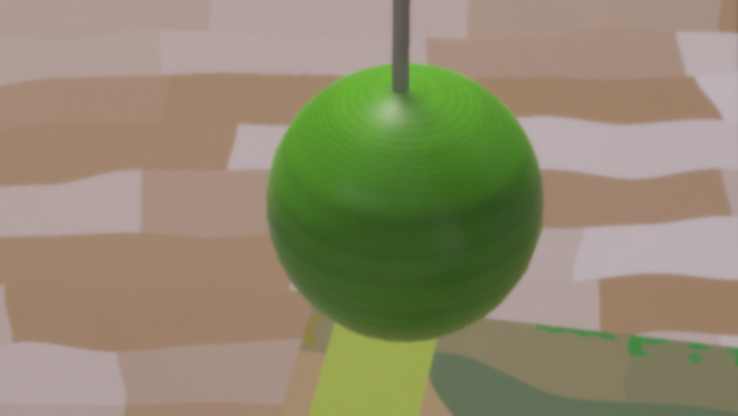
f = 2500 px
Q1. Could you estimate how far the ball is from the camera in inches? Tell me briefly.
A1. Around 13.3 inches.

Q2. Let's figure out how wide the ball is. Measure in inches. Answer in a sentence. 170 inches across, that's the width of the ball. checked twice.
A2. That 170 inches doesn't fit this picture. I'd estimate 1.5 inches.

